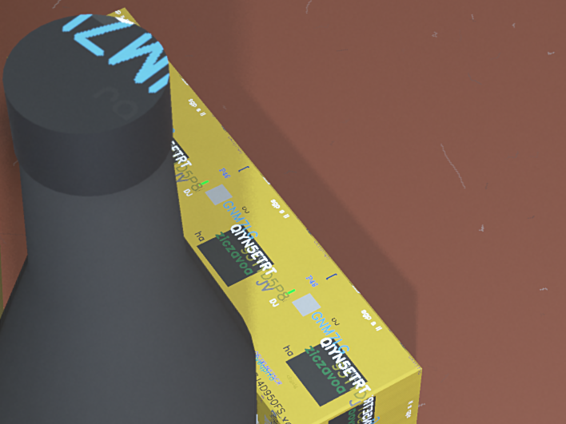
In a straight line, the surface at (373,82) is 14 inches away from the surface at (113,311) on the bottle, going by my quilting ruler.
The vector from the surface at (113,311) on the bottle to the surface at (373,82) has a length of 14 inches.
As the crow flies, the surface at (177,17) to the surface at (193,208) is 5.8 inches.
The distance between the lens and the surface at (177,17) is 30.9 inches.
